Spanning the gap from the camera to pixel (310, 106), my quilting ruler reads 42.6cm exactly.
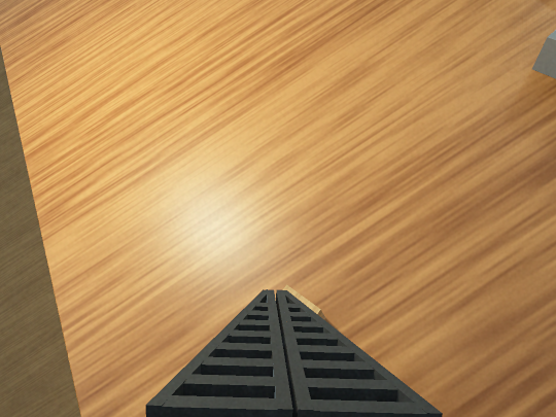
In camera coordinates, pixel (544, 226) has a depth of 30.3cm.
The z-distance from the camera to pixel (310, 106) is 42.6cm.
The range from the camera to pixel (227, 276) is 34.7cm.
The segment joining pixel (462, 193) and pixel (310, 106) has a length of 19.3cm.
